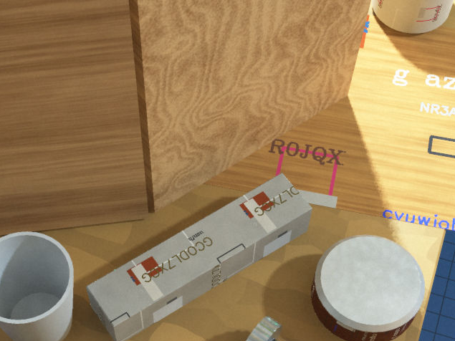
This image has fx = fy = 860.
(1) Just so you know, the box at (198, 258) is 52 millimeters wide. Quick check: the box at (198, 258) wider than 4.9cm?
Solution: Yes
